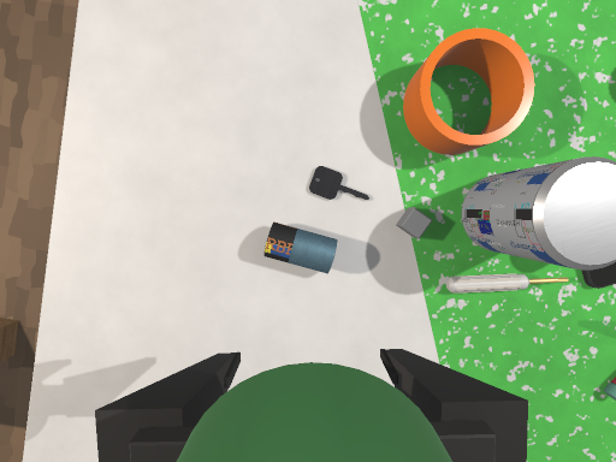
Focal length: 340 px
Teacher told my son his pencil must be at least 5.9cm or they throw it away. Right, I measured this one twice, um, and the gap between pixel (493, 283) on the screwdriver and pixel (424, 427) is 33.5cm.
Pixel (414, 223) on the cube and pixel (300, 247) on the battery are 12.2cm apart.
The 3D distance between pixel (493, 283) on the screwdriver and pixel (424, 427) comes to 33.5cm.
